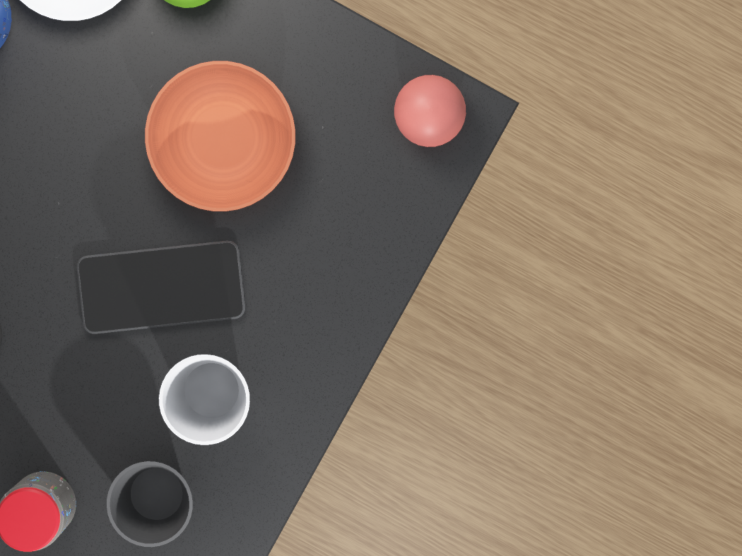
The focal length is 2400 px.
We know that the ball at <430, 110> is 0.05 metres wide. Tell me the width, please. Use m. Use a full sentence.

The width of the ball at <430, 110> is 0.05 metres.

